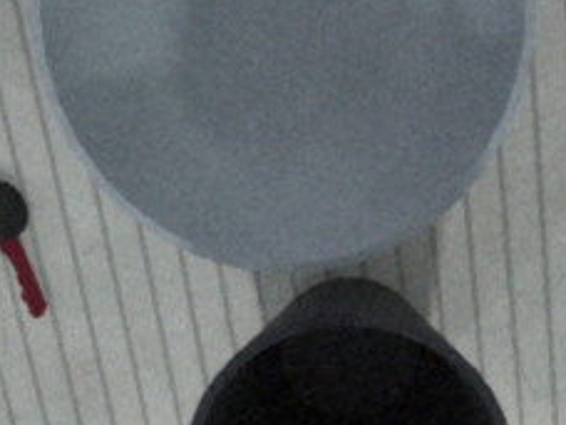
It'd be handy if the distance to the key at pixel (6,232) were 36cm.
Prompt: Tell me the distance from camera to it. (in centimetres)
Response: 25.9

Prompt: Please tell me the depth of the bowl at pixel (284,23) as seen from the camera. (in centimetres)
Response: 23.9

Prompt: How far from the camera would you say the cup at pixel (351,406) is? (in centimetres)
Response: 25.5

